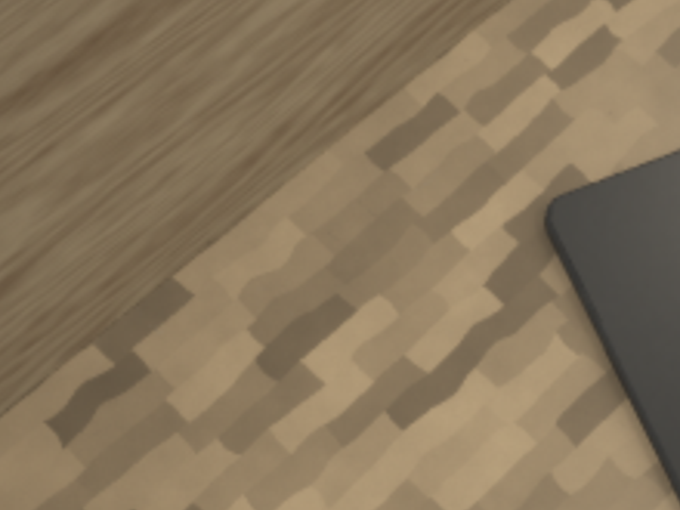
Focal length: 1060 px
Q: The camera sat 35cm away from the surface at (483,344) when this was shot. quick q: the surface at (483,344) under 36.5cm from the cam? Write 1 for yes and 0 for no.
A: 1
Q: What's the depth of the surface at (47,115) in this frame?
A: approx. 130.7cm
